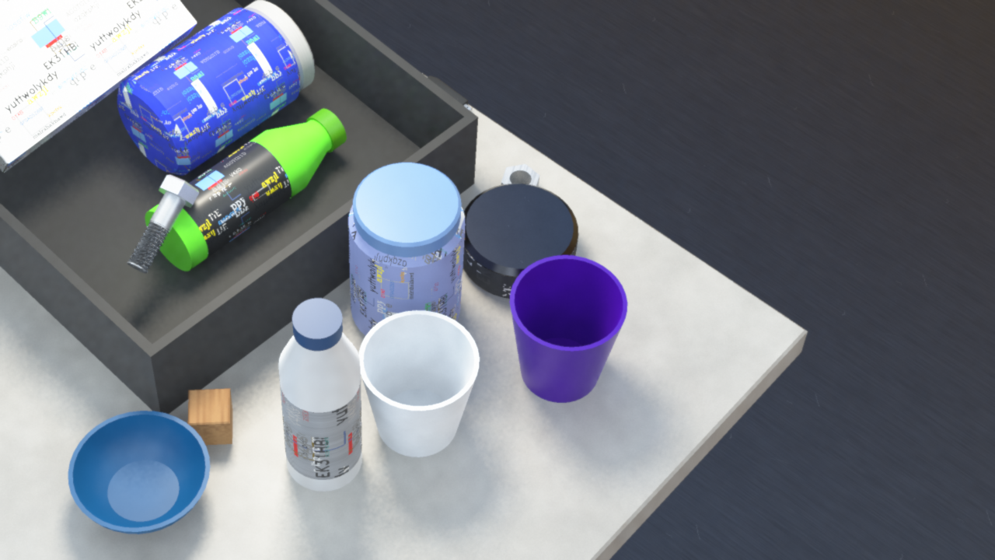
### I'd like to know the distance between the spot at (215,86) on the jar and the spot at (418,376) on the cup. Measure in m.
0.262 m

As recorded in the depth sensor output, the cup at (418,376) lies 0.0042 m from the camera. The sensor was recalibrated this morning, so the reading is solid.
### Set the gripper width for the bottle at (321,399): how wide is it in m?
0.05 m

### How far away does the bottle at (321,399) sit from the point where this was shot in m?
1.169 m

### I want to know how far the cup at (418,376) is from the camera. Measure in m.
About 1.296 m, going by the photo. Is 0.0042 m a typo?

